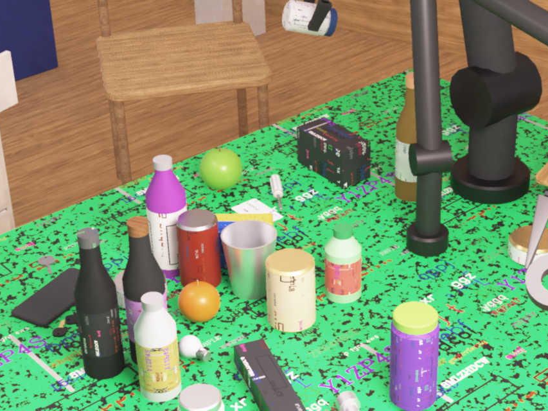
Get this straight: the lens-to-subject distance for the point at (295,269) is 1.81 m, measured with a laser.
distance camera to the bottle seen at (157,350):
1.68 m
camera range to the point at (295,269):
1.81 m
